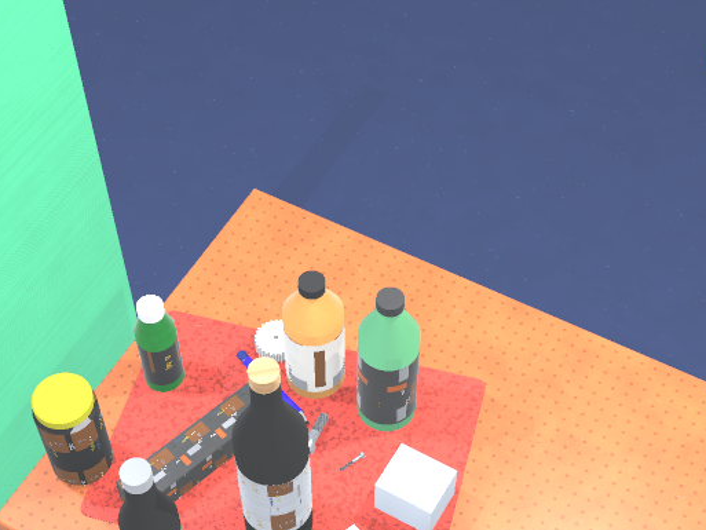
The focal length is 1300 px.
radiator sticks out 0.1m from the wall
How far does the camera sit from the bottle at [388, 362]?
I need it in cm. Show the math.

True span ≈ 6.5 cm
Edges: (358, 358), (419, 358)
Span in pixels = 419 − 358 = 61 px
Depth = focal length × true span ÷ span in pixels = 1300 × 6.5 ÷ 61 = 138.5 cm
